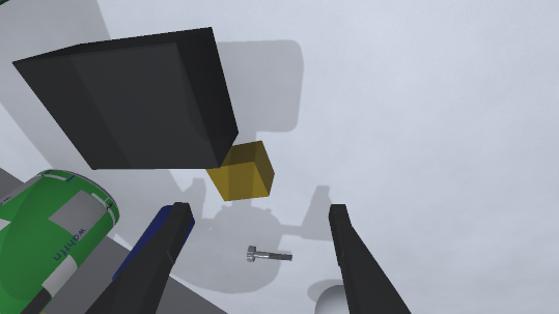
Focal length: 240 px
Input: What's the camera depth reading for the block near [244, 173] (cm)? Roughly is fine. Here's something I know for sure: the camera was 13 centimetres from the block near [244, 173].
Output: 13
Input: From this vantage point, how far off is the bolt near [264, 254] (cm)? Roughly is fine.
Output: 20
